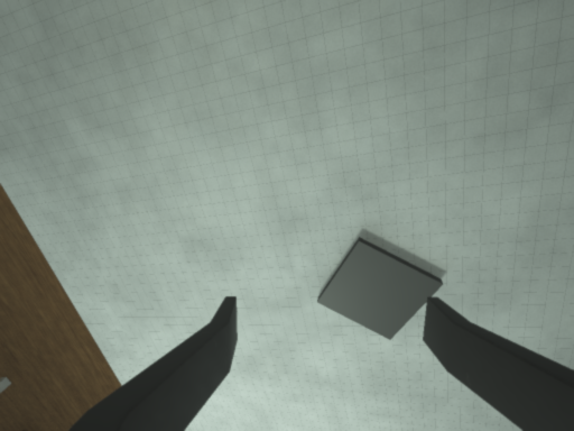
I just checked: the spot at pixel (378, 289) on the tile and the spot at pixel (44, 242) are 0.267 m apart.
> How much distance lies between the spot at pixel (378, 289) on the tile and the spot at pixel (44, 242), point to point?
0.267 m.
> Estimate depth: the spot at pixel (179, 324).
0.256 m.
